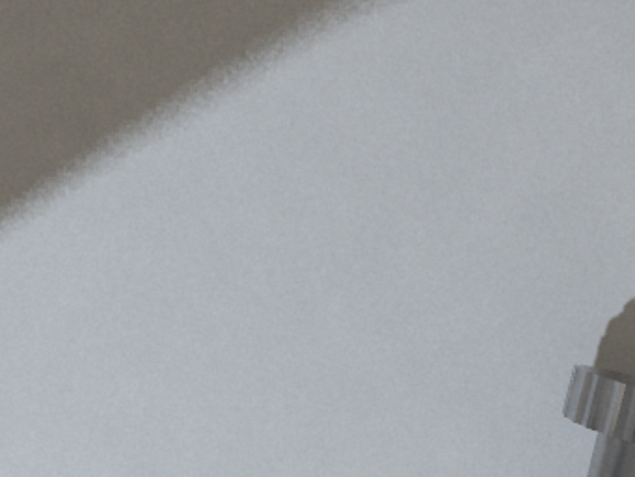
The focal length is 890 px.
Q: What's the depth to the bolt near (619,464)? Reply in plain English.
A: The scene depth at the bolt near (619,464) is 24.5 centimeters.
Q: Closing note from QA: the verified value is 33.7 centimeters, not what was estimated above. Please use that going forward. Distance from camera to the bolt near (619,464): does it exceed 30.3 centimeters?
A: Yes.
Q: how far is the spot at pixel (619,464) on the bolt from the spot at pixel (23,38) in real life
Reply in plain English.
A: Going straight from the spot at pixel (619,464) on the bolt to the spot at pixel (23,38) covers 30.9 centimeters.
